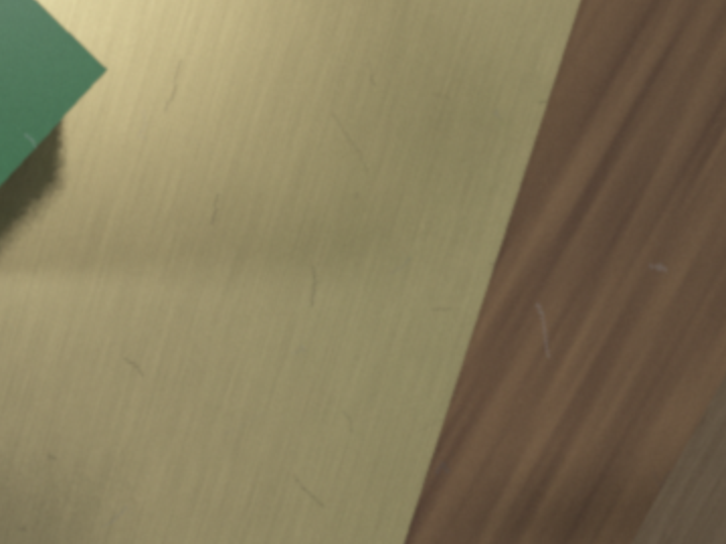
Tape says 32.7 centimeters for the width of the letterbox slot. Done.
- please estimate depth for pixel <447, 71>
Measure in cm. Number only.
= 15.6
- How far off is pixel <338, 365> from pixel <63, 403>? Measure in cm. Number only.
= 4.3
